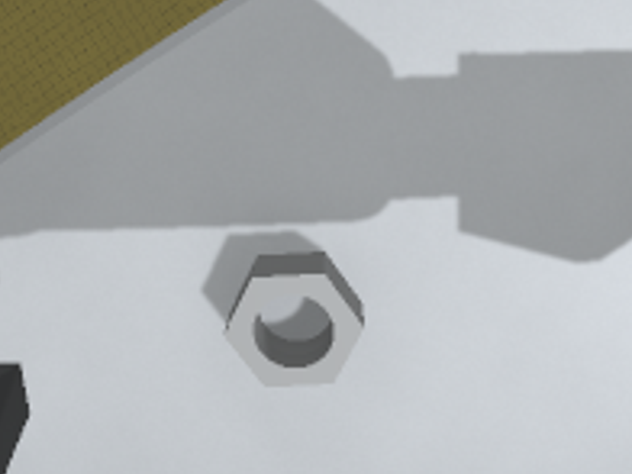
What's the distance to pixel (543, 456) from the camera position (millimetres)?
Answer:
155
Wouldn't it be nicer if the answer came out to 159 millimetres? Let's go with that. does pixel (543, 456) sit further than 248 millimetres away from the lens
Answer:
No.
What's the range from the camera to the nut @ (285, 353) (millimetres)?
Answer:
143
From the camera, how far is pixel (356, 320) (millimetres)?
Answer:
136
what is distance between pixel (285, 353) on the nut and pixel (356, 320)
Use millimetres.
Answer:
15
